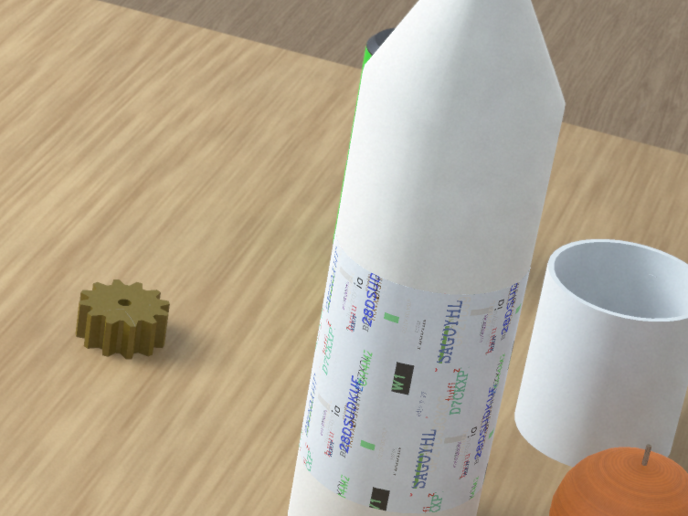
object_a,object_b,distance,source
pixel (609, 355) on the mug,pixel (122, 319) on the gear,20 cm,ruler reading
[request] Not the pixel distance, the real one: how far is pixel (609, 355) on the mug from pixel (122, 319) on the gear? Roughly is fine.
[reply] 20 cm.
